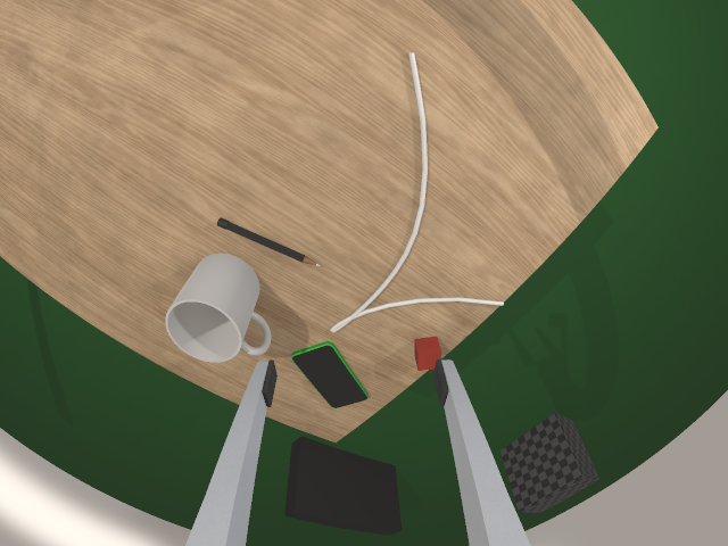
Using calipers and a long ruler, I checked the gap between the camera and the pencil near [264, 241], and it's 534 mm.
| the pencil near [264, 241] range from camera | 534 mm |
